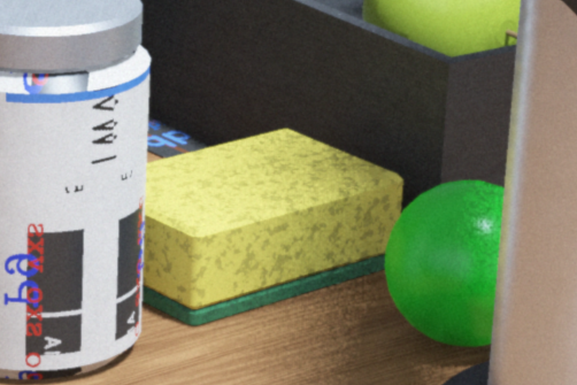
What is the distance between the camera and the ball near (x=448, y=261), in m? 0.918 meters.
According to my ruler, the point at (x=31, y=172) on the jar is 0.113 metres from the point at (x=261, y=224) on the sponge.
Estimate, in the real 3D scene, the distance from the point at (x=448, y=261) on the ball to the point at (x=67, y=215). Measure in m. 0.13 meters.
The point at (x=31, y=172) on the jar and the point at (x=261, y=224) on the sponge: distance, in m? 0.113 meters.
